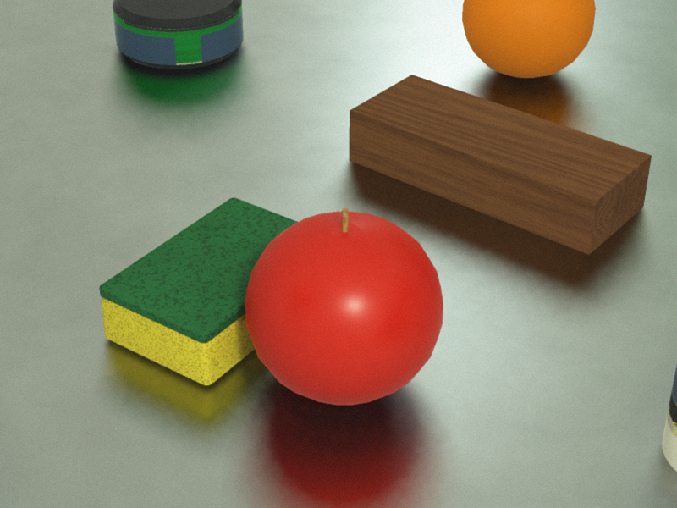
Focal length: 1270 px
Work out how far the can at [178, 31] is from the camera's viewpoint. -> about 80.8 centimetres
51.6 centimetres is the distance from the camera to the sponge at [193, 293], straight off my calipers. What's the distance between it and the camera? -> 51.6 centimetres
